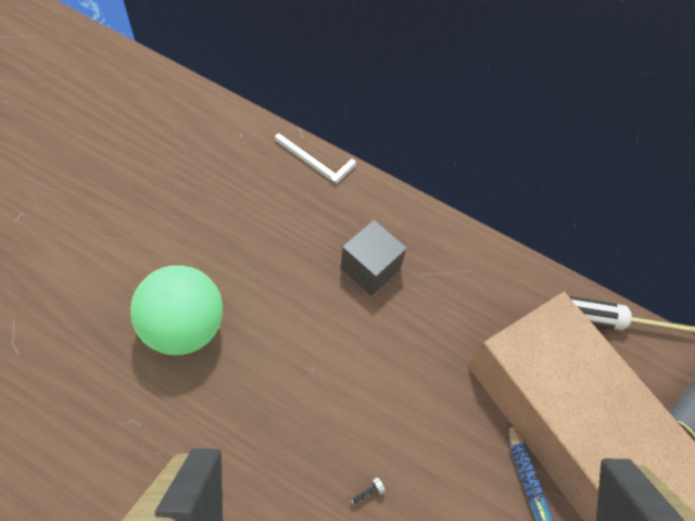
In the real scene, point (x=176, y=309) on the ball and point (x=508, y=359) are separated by 19 cm, point to point.
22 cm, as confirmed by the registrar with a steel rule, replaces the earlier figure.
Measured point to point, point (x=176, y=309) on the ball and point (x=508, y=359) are 22 cm apart.
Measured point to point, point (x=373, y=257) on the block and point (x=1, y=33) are 42 cm apart.
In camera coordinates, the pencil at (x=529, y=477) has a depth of 42 cm.
